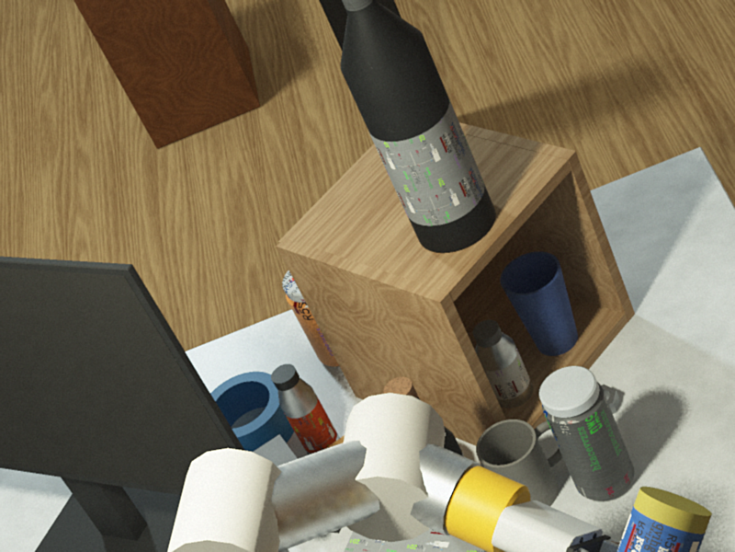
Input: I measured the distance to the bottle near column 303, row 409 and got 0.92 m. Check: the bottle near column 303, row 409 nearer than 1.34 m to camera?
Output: Yes
